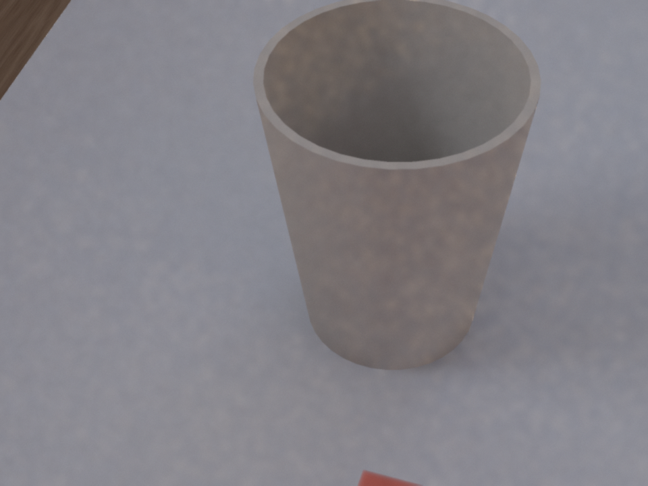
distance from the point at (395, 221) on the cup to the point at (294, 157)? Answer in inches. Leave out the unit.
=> 1.3
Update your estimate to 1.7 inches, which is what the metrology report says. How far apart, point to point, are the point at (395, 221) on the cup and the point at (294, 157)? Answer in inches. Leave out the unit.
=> 1.7
